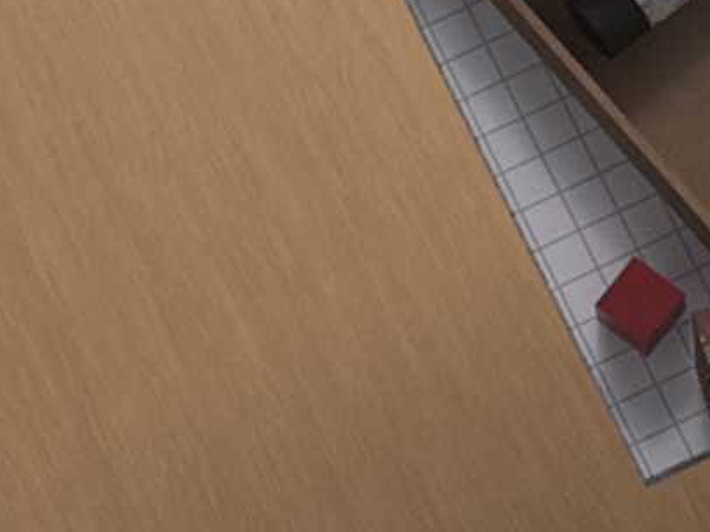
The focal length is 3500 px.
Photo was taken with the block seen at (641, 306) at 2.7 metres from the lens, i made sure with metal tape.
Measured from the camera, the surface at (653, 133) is 2.78 metres away.
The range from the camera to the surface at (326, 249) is 3.75 metres.
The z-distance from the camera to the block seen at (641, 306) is 2.7 metres.
